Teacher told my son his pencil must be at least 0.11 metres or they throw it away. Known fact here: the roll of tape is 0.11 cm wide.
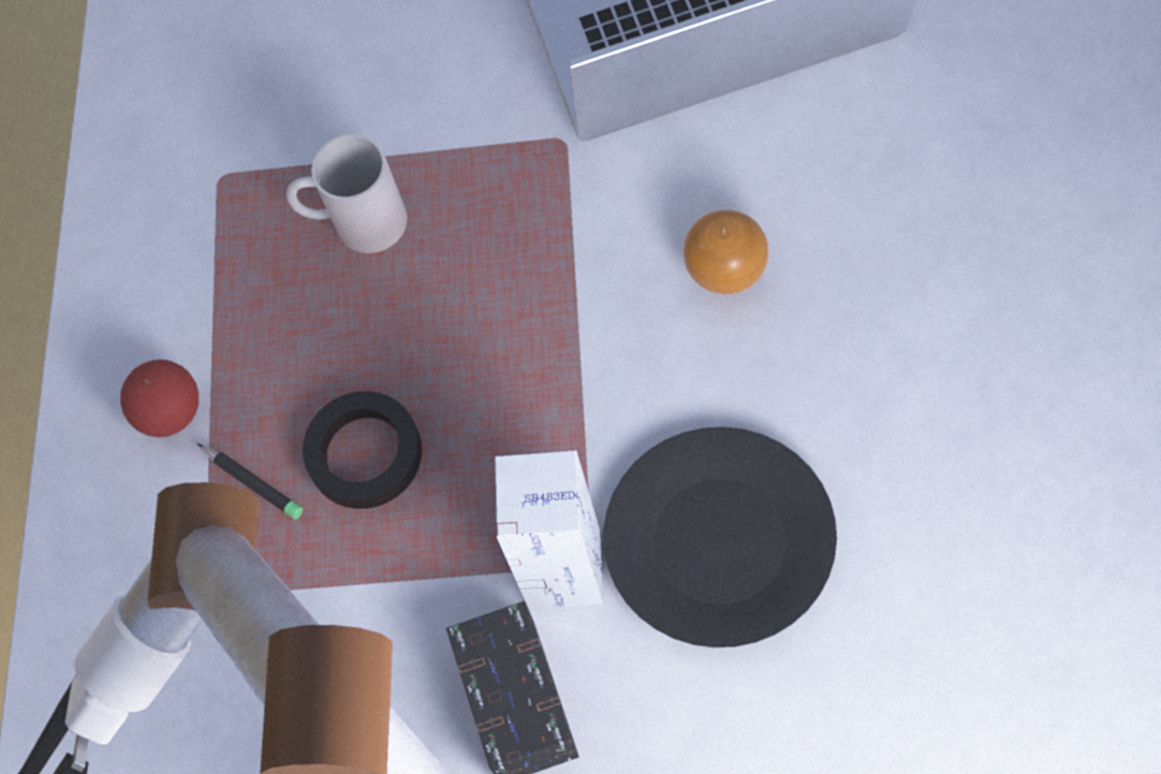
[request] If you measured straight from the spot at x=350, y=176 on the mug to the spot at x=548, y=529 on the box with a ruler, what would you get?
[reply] 0.52 metres
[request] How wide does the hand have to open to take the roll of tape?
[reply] Roughly 0.11 metres. The 0.11 cm figure must have the wrong number or unit.
